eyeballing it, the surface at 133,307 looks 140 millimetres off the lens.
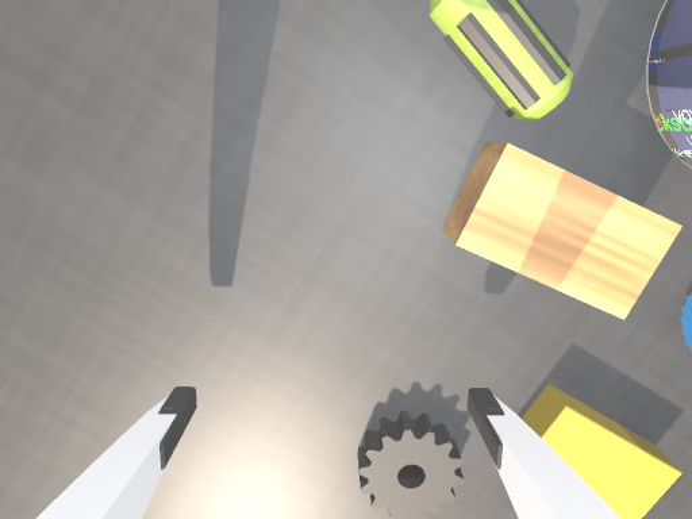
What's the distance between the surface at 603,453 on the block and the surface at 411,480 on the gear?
63 millimetres
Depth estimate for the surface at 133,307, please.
163 millimetres
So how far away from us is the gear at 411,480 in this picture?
172 millimetres
